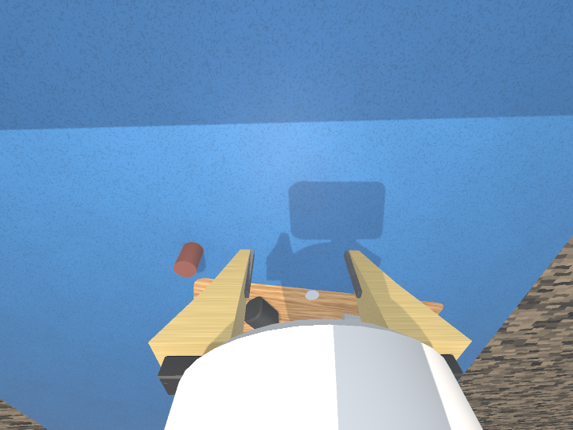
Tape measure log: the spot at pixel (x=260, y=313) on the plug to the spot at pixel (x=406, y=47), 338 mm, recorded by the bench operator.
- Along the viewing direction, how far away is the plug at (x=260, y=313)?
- 340 mm
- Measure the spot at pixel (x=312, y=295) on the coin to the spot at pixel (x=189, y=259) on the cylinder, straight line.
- 188 mm
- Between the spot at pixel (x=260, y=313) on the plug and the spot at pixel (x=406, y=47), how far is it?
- 338 mm
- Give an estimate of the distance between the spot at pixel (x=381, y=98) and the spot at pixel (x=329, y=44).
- 67 mm
